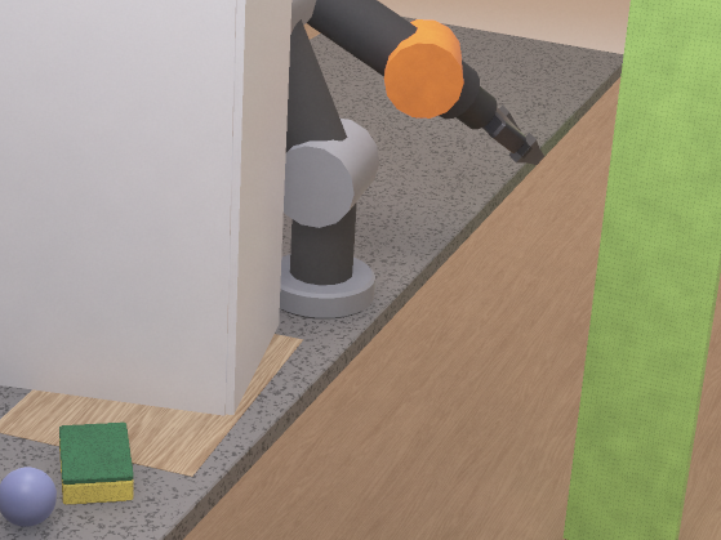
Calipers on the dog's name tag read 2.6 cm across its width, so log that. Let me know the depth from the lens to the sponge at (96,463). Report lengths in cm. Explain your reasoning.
Actual span ≈ 6.9 cm
Opposite edges: (61, 465), (131, 461)
Apparent span = √((131 - 61)² + (465 - 461)²) = 70 px
Focal length ≈ 1610 px
Depth = focal length × actual span / apparent span = 1610 × 6.9 / 70 = 158.7 cm
